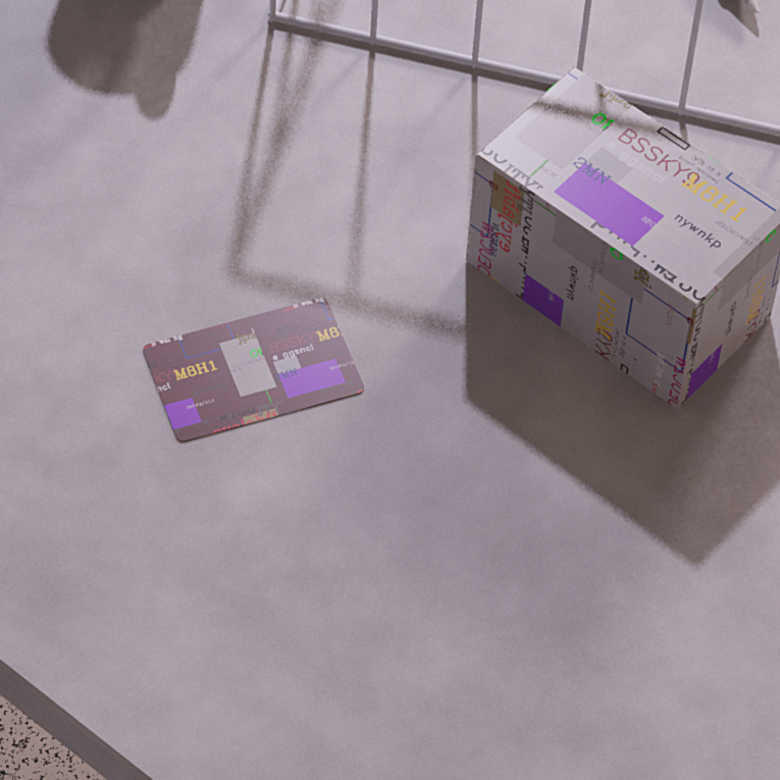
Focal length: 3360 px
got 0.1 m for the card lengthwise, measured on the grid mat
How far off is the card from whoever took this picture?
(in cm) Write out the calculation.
Real span = 10.0 cm (from the question)
Edge pixels: (160, 394), (345, 343)
Span in the image = sqrt((345 - 160)**2 + (394 - 343)**2) = 192 px
Depth = focal length * real span / span in the image = 3360 * 10.0 / 192 = 175.0 cm
